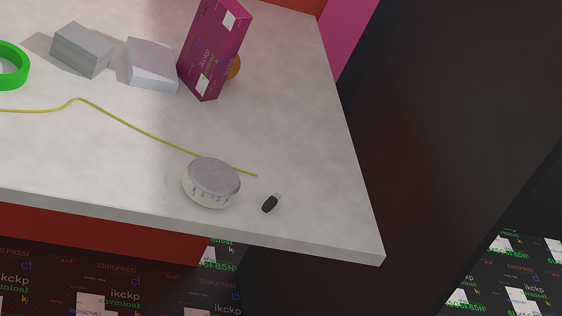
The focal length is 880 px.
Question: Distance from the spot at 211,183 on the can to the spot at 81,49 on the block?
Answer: 1 ft

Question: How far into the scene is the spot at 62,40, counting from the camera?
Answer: 5 ft

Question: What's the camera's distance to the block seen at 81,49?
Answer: 5 ft

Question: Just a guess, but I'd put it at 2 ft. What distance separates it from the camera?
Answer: 5 ft

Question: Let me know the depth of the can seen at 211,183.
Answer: 4 ft

